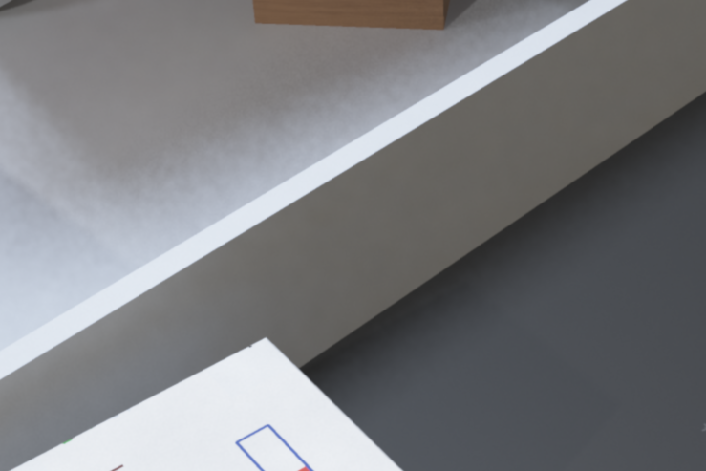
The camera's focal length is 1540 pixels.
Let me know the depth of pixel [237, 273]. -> 522 mm
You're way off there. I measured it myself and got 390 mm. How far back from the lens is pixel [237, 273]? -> 390 mm
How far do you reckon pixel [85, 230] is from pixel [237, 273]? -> 101 mm
